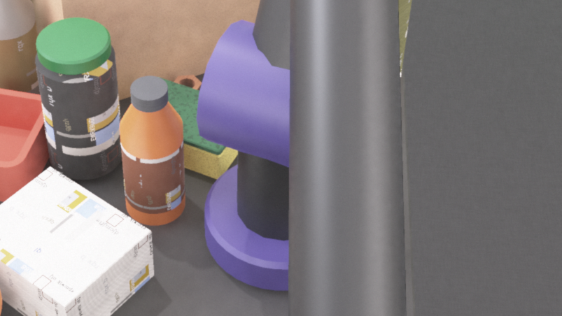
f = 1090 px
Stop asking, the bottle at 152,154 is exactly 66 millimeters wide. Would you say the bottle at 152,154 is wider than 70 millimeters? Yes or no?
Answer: No
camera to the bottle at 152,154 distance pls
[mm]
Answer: That's 1147 millimeters.
